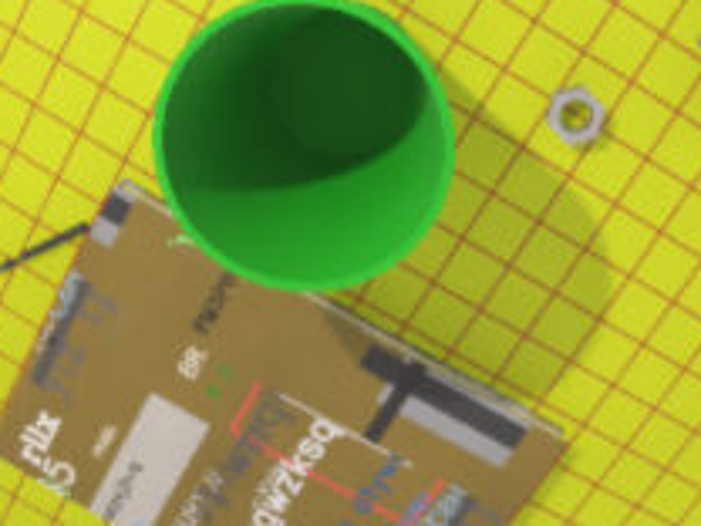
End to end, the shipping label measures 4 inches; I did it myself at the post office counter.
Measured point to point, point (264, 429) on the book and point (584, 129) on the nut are 7 inches apart.
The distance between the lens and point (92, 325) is 17 inches.
